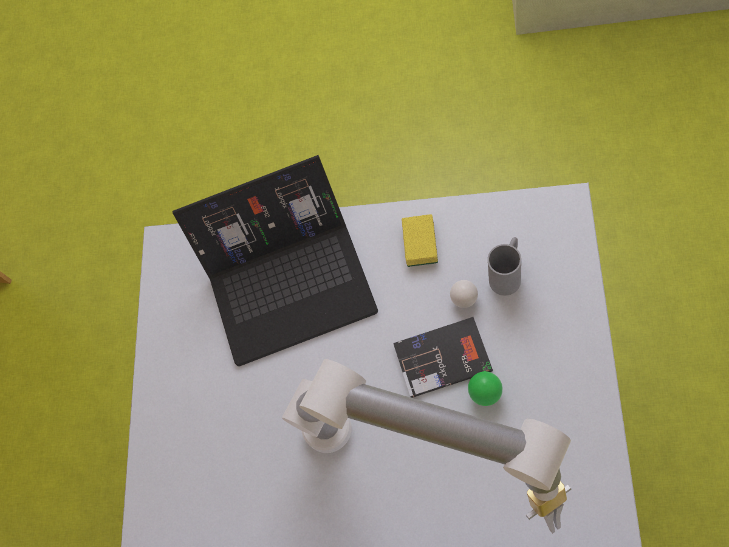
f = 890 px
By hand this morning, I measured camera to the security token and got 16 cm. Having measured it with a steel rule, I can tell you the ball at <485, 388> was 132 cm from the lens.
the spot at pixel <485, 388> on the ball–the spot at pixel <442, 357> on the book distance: 10 cm
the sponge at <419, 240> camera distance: 146 cm
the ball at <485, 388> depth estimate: 132 cm
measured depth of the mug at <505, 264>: 143 cm
